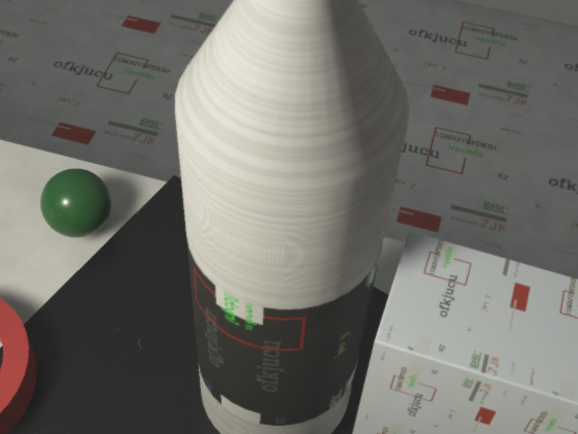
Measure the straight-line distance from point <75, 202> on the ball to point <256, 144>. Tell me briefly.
It's about 274 mm.
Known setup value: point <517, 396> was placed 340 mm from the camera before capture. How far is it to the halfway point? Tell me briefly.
That comes to 170 mm.
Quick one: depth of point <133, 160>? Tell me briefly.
That's 1668 mm.
